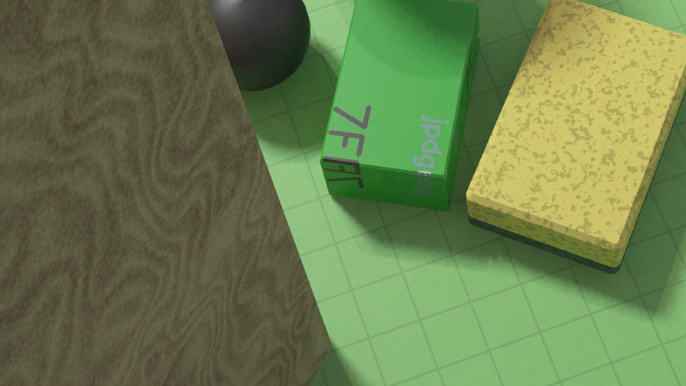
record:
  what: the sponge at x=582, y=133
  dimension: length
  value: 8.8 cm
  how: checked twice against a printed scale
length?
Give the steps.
Physical size ≈ 8.8 cm (your figure)
No estimate is needed, so the answer is 8.8 cm.
